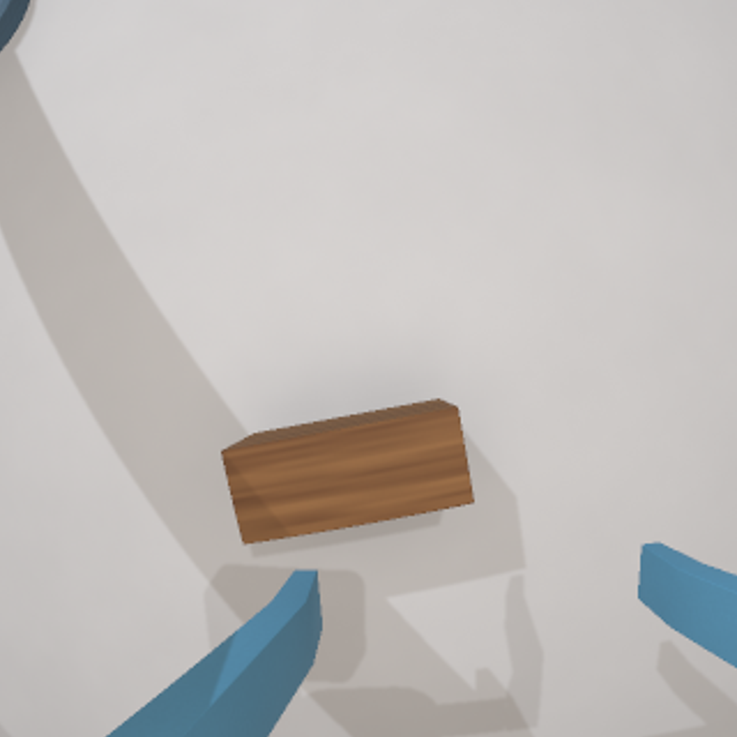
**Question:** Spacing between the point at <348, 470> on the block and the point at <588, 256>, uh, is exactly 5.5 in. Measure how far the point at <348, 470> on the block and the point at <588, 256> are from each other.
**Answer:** 5.5 in

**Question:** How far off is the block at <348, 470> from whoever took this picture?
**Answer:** 6.6 in

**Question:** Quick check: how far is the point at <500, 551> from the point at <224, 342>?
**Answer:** 5.8 in

